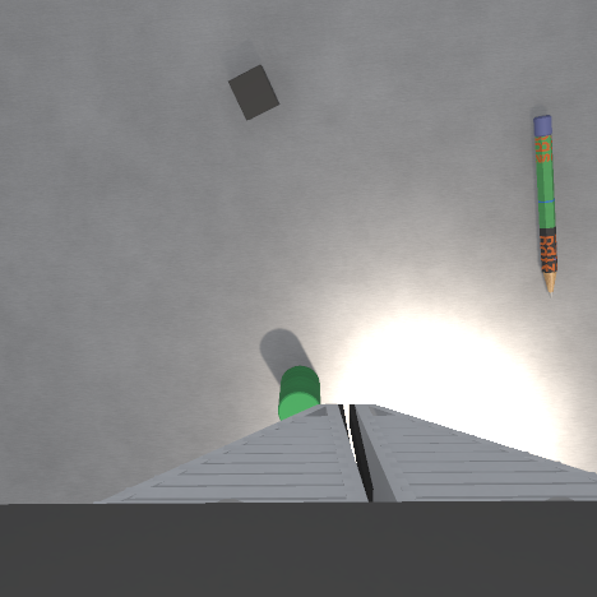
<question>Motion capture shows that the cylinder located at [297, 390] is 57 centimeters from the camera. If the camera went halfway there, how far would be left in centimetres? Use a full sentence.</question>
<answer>Going by the figure you gave, it's 28.5 centimeters.</answer>
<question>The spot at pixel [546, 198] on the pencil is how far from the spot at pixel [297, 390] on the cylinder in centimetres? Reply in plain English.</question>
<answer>Straight-line distance, the spot at pixel [297, 390] on the cylinder to the spot at pixel [546, 198] on the pencil: 28.2 centimeters.</answer>
